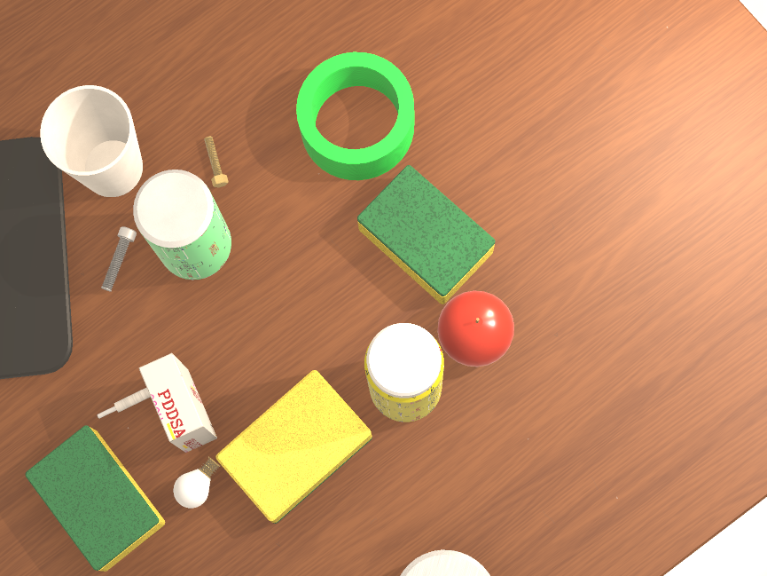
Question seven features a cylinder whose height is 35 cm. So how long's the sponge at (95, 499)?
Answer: approx. 10.8 cm
